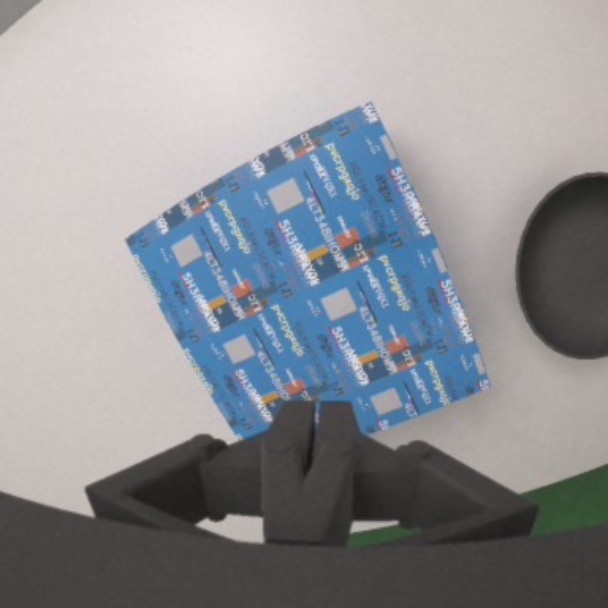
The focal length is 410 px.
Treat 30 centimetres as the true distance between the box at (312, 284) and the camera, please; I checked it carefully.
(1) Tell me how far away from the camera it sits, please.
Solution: 30 centimetres
